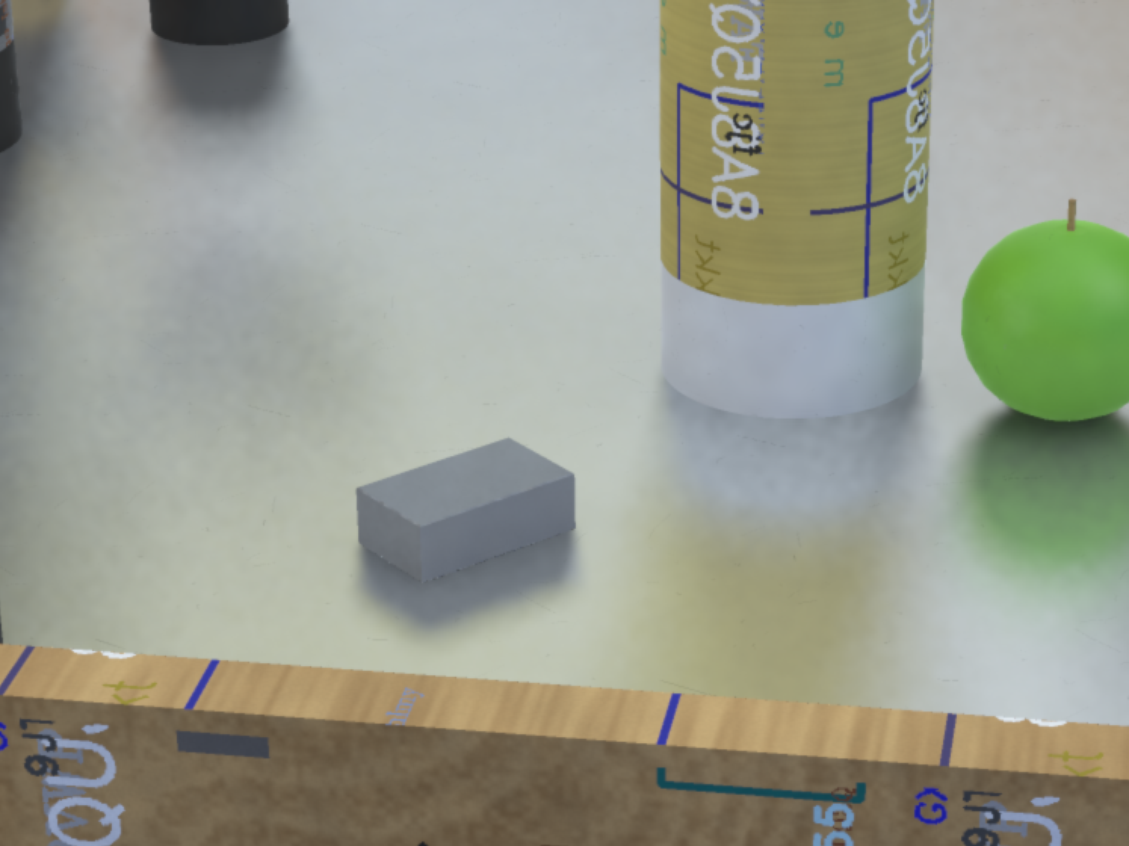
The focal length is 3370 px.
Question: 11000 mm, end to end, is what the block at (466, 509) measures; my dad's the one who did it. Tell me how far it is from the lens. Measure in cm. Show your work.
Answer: 11000 mm can't be right, so I'll go by the picture.
Real size ~ 6.6 cm
Endpoints: (362, 544), (571, 474)
Apparent size = sqrt((571 - 362)**2 + (544 - 474)**2) = 220 px
Distance from the camera = focal length * real size / apparent size = 3370 * 6.6 / 220 = 101.1 cm
